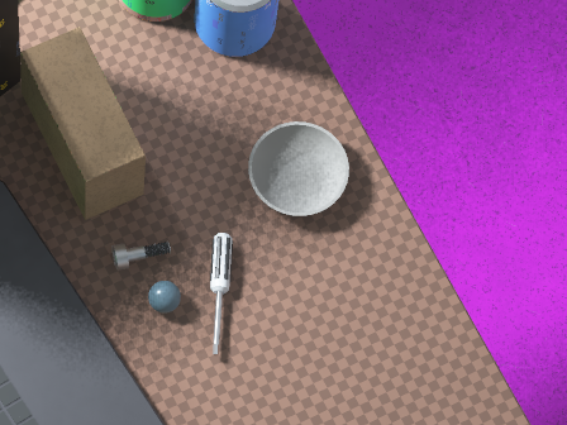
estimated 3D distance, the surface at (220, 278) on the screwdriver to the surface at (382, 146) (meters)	1.01
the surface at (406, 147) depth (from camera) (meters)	4.01
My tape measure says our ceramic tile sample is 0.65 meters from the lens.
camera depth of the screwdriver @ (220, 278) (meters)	3.03
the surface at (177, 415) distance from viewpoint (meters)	3
